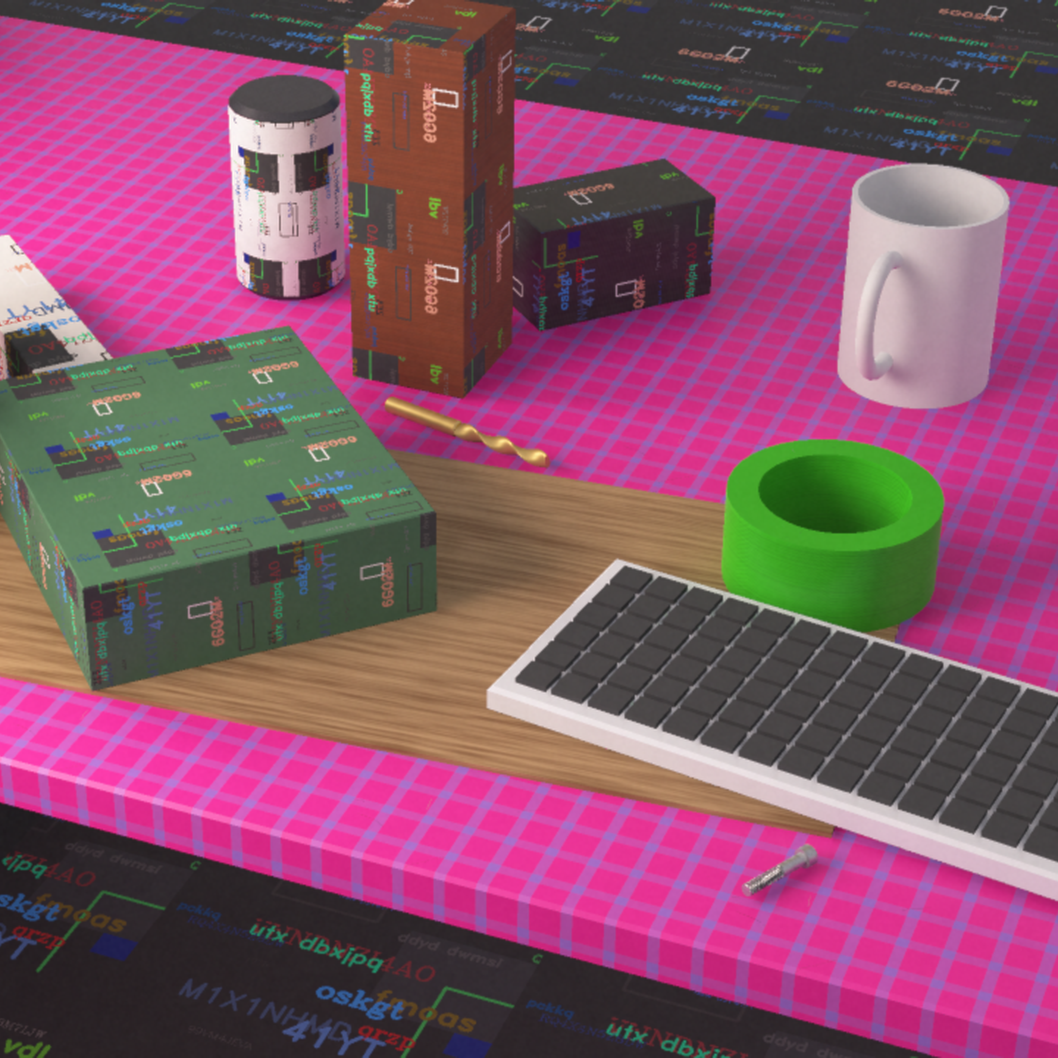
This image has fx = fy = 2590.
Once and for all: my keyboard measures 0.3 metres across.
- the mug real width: 0.08 metres
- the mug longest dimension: 0.14 metres
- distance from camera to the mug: 1.42 metres
